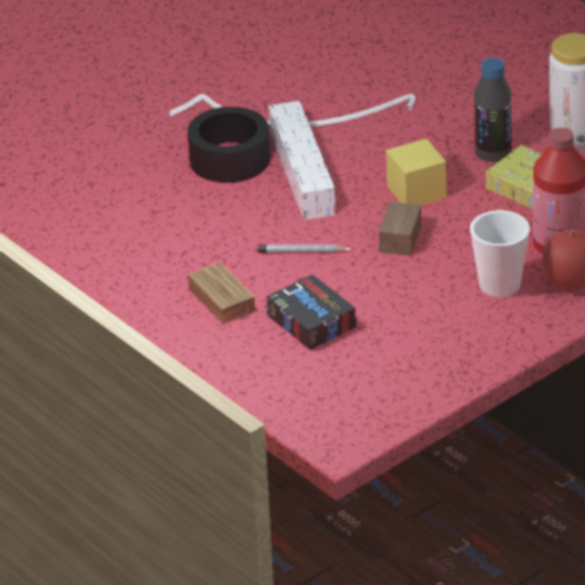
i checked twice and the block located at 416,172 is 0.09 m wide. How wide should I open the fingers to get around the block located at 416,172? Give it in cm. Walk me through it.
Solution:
Physical size ≈ 9.0 cm, as given
There's nothing to calculate: the width is 9.0 cm.
